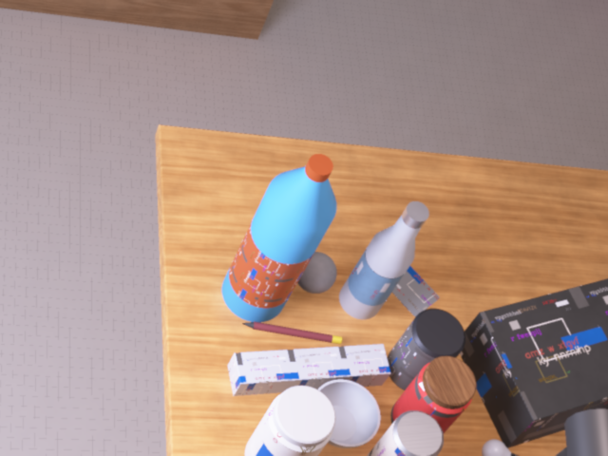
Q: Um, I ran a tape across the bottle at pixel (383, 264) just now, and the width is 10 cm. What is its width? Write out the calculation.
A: Physical size = 10.0 cm (from the question)
There's nothing to calculate: the width is 10.0 cm.
